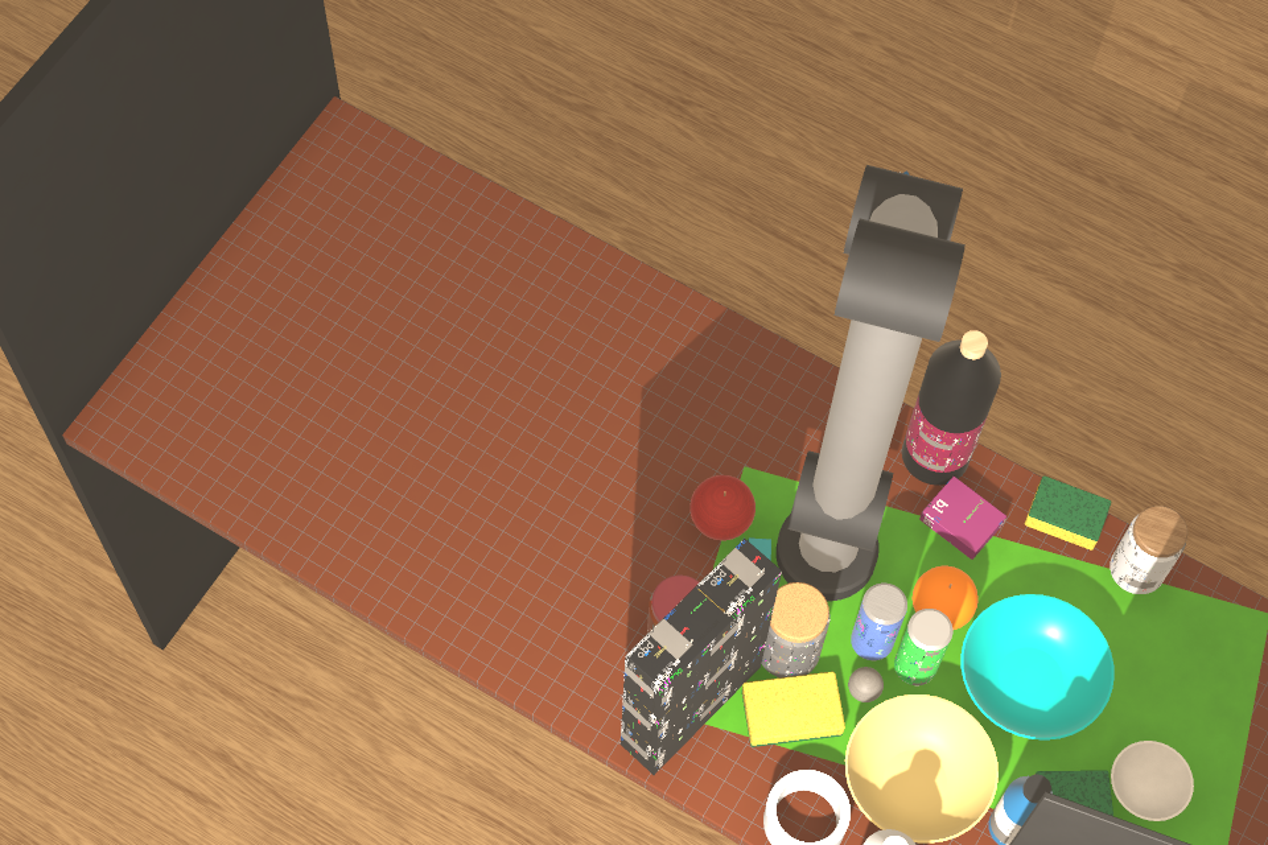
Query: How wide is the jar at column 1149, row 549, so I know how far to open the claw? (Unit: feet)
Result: ~0.2 feet
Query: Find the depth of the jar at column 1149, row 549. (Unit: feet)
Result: ~8.7 feet
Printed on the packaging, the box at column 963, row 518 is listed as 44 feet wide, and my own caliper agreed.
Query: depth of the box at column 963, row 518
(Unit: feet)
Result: ~9.1 feet
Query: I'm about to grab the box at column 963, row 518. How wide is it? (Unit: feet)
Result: Roughly 0.3 feet. The 44 feet figure must have the wrong number or unit.
